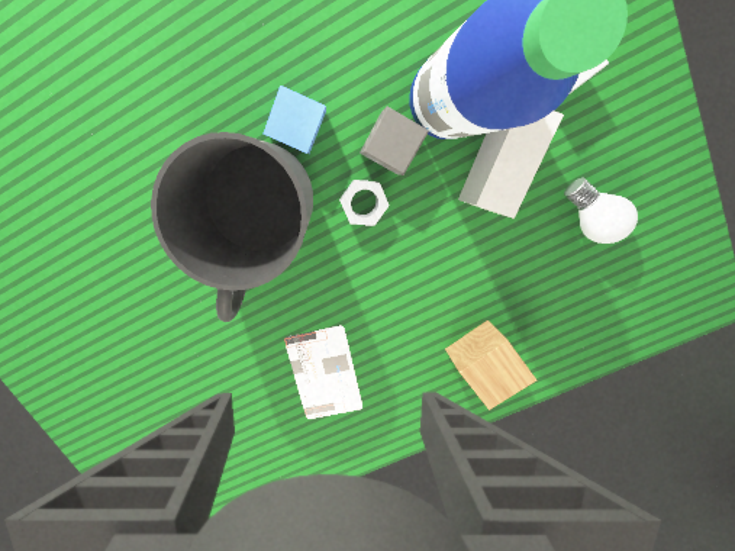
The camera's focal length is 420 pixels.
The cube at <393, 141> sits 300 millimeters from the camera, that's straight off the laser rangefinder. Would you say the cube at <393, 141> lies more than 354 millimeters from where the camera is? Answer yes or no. No.
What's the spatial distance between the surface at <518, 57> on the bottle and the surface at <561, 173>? Straight line: 190 millimeters.
